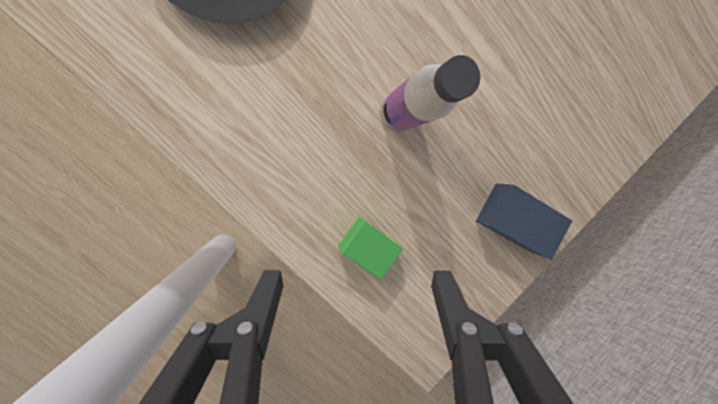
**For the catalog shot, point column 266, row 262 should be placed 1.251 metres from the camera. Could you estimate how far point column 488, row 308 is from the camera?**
roughly 0.408 metres

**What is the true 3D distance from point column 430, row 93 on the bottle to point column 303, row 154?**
roughly 0.159 metres

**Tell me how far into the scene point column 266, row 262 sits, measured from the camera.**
roughly 1.195 metres

